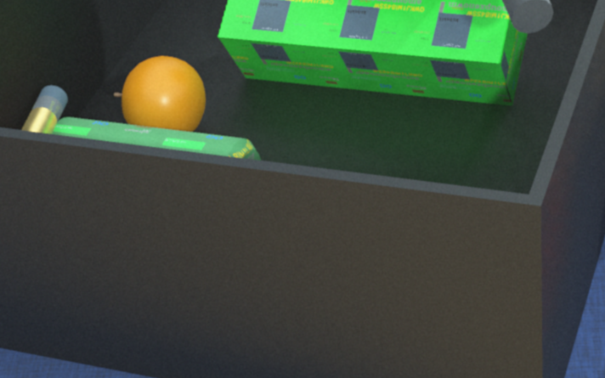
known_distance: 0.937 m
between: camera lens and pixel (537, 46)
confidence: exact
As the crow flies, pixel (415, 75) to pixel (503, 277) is 0.285 m.
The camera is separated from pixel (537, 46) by 0.937 m.
